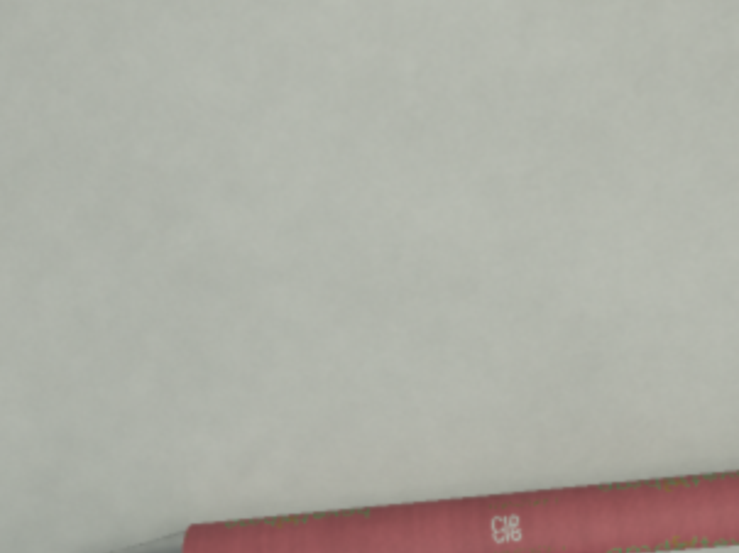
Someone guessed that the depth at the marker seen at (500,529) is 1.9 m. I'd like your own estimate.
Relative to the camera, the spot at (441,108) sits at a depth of 0.136 m.
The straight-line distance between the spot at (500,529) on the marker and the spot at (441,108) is 0.067 m.
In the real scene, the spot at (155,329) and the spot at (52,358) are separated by 0.019 m, point to point.
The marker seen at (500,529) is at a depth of 0.162 m.
